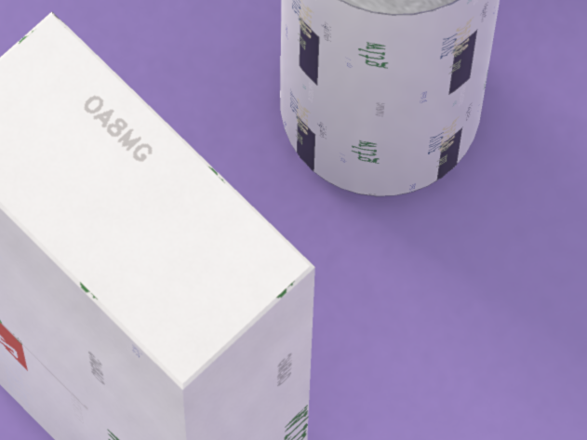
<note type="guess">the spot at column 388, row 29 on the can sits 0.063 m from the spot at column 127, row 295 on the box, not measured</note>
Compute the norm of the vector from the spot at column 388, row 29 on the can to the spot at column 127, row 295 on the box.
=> 0.116 m
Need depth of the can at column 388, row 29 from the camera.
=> 0.823 m
